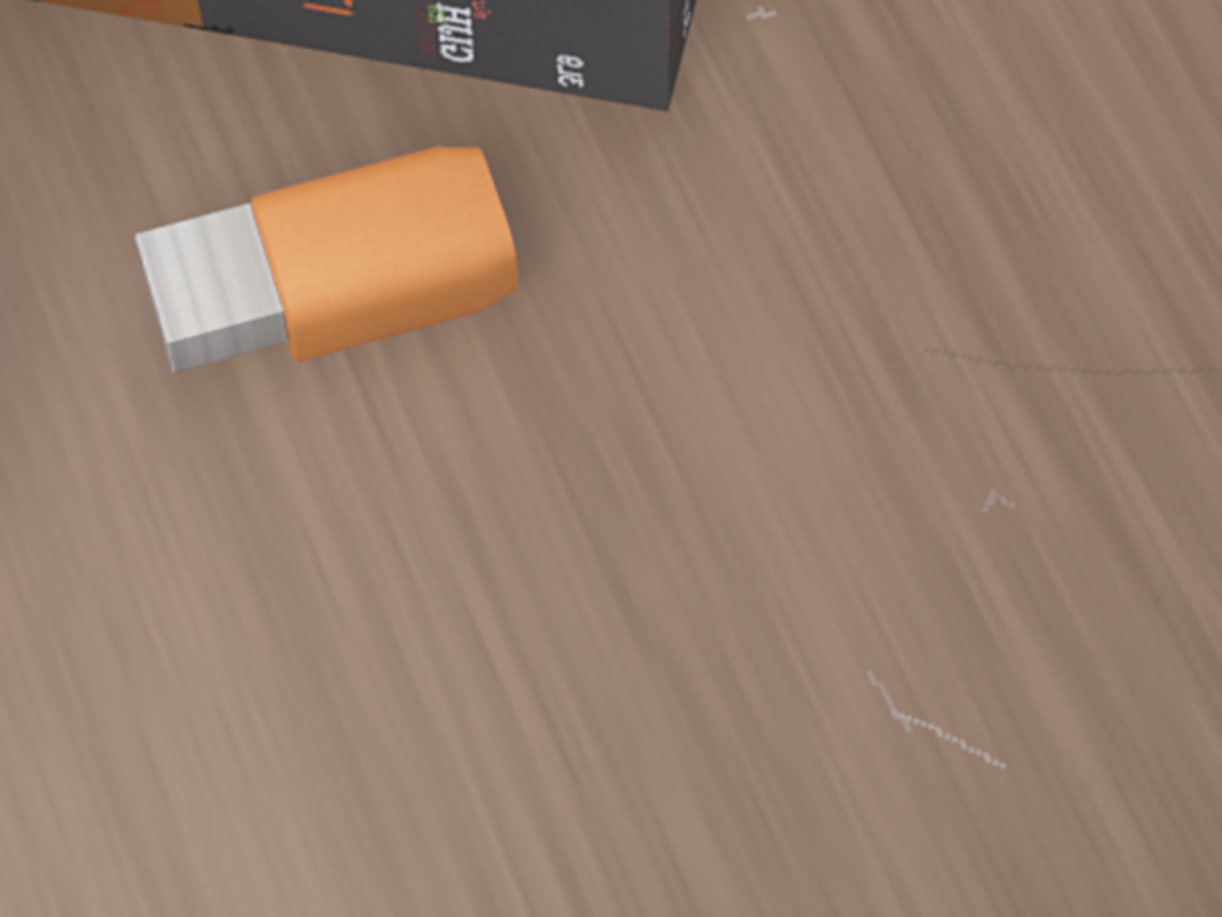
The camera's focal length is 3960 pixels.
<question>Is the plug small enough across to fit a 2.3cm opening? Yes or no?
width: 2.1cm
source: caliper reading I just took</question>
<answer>Yes</answer>
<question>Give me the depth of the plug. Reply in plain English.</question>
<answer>Depth: 48.4cm.</answer>
